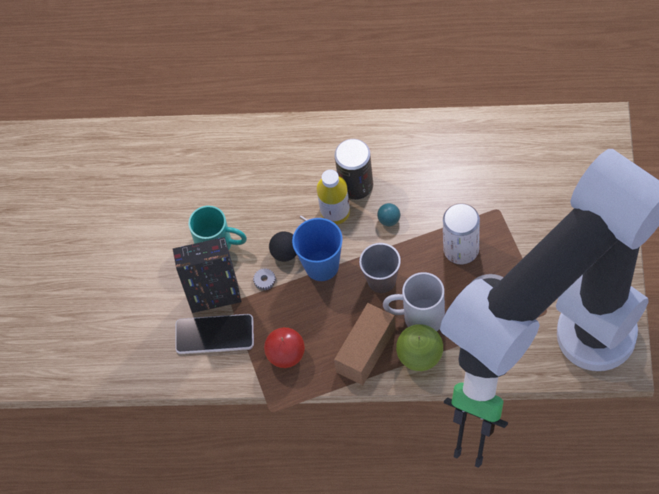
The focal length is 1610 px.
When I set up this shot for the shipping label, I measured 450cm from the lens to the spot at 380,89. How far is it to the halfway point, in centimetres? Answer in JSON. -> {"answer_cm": 225}
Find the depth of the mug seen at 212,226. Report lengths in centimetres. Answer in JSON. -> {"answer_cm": 343}
